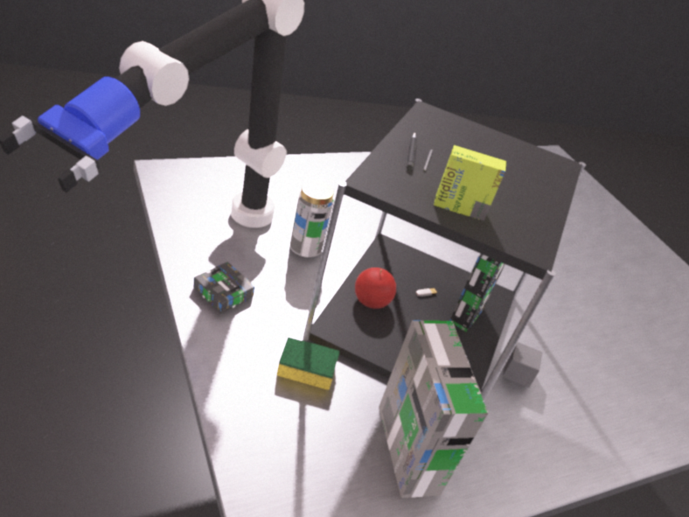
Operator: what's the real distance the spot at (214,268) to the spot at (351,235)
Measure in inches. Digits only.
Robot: 12.9
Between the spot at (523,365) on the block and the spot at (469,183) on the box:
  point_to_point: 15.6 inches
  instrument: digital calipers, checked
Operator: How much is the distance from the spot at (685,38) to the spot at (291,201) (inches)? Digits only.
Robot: 127.1
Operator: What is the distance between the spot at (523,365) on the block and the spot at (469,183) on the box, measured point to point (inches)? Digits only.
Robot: 15.6
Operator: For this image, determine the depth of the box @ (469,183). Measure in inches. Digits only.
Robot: 34.1
